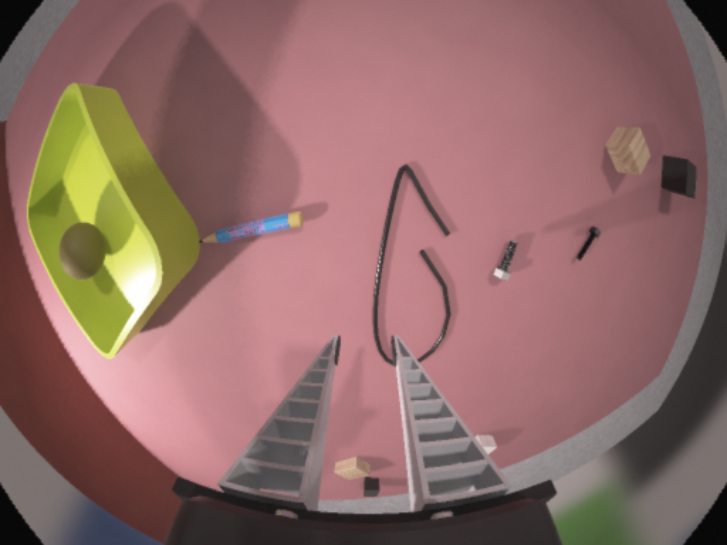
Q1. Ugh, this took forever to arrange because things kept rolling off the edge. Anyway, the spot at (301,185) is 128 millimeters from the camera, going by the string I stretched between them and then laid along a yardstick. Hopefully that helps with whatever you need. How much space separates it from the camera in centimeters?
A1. 12.8 centimetres

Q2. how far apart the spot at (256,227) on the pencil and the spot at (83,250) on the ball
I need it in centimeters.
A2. approx. 13.8 centimetres

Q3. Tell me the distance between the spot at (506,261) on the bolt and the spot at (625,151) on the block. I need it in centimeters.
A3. approx. 12.2 centimetres

